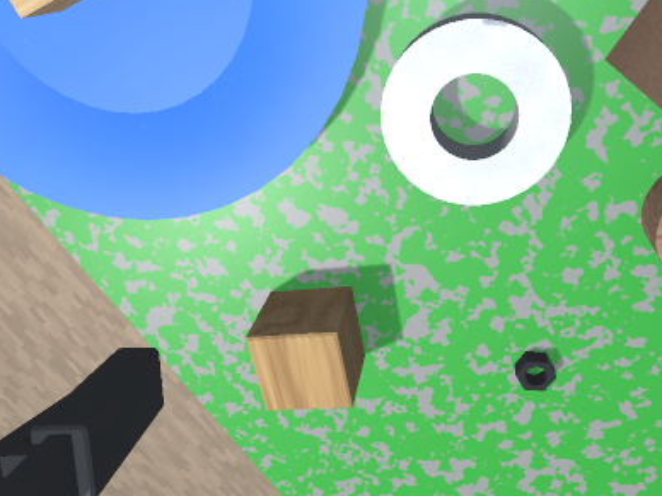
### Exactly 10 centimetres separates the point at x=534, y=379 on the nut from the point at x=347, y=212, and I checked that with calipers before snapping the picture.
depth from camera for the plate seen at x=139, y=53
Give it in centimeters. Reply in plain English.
The camera depth at the plate seen at x=139, y=53 is 21.1 centimetres.

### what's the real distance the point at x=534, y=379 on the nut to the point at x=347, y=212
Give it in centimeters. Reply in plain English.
As the crow flies, the point at x=534, y=379 on the nut to the point at x=347, y=212 is 10 centimetres.

